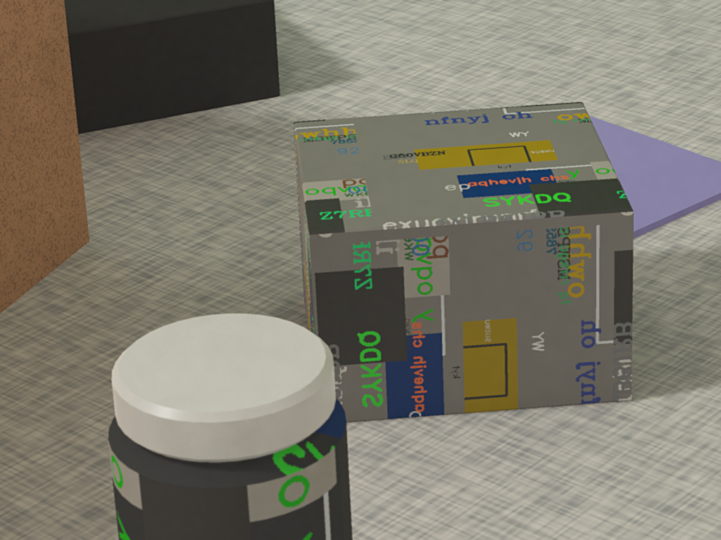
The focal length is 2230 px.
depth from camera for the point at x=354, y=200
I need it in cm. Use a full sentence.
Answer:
The distance between the lens and the point at x=354, y=200 is 76.4 cm.
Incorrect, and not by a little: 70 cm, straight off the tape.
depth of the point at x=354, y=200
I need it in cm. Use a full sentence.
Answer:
The camera is separated from the point at x=354, y=200 by 70 cm.
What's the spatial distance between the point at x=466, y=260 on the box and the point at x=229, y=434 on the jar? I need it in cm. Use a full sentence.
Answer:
Between the point at x=466, y=260 on the box and the point at x=229, y=434 on the jar, the distance is 18.2 cm.
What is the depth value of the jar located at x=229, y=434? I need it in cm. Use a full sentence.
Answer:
In camera coordinates, the jar located at x=229, y=434 has a depth of 52.2 cm.
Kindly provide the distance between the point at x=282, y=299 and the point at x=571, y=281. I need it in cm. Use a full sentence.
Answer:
The distance from the point at x=282, y=299 to the point at x=571, y=281 is 13.5 cm.
